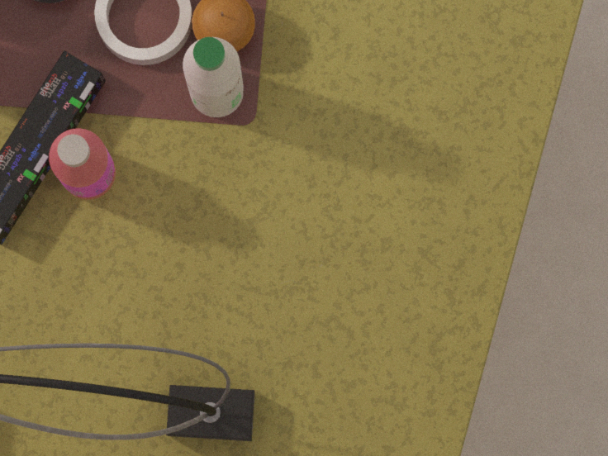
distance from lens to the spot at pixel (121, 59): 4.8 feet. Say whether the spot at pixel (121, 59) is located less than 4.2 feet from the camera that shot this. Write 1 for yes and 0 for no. 0
